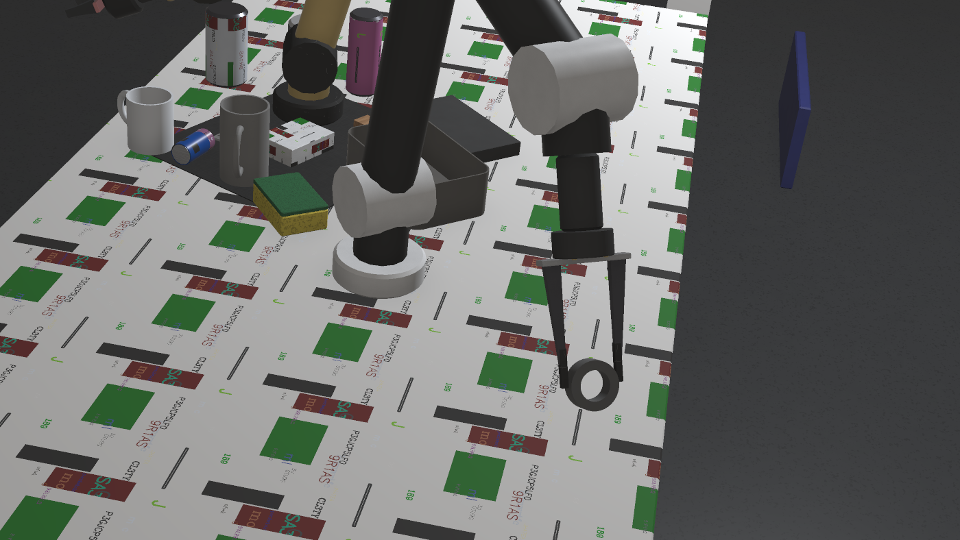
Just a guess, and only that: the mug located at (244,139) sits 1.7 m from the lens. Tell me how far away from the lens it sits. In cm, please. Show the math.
Physical size: about 12.8 cm
Edges: (244, 186), (245, 94)
Size in the image = sqrt((245 - 244)^2 + (186 - 94)^2) = 92 px
Focal length: about 1380 px
Distance = focal length * physical size / size in the image = 1380 * 12.8 / 92 = 192.0 cm
